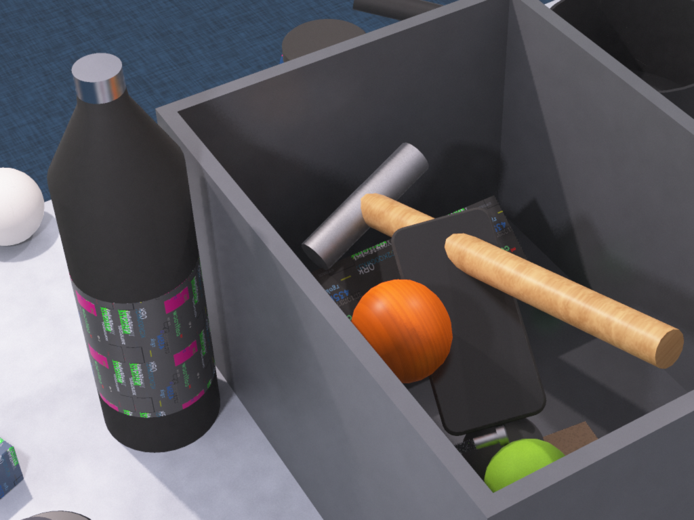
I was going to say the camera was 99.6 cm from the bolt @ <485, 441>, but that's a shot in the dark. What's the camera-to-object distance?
I'd estimate 85.1 cm.
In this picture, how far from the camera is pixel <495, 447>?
87.5 cm, roughly.
